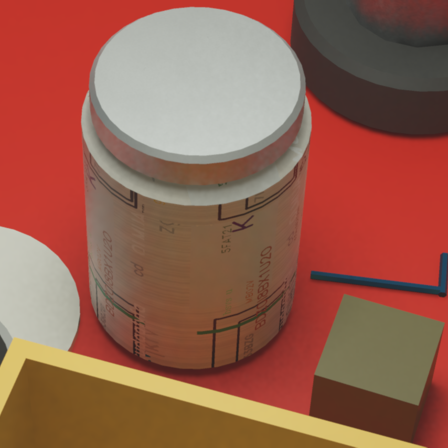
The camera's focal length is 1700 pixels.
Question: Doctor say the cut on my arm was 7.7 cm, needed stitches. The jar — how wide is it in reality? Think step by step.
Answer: Depth ≈ 62.0 cm
Edges: (84, 188), (305, 188)
Apparent size = 305 - 84 = 221 px
Physical size = depth × apparent size / focal length = 62.0 × 221 / 1700 = 8.1 cm
